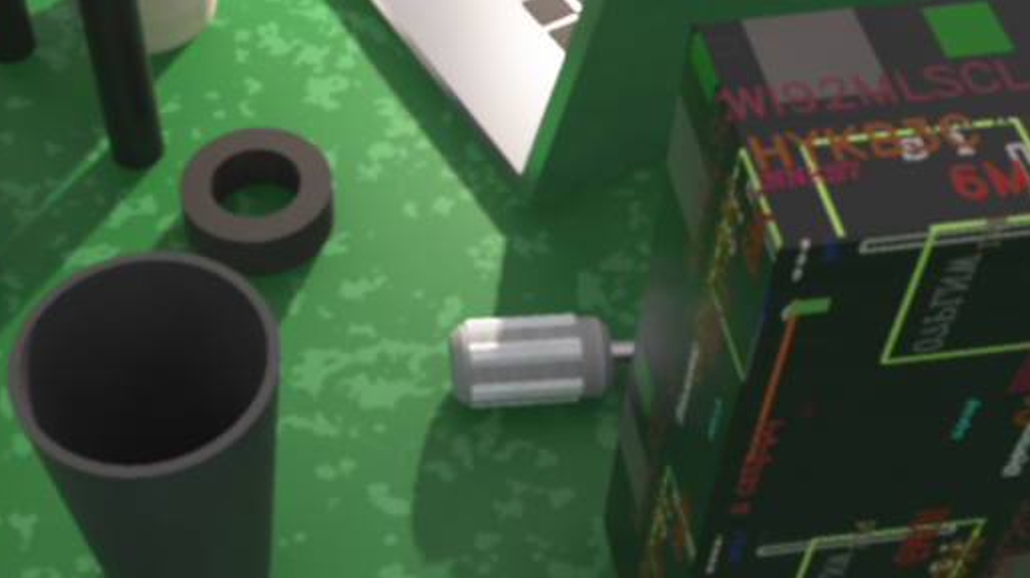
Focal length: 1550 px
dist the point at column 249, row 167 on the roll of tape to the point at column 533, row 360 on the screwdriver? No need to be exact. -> 5 inches
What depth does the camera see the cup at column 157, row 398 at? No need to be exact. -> 17 inches
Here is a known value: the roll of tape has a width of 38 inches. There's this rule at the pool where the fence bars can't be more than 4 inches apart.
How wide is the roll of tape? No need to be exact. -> 38 inches can't be right. It looks like about 2 inches.
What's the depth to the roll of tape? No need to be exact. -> 22 inches
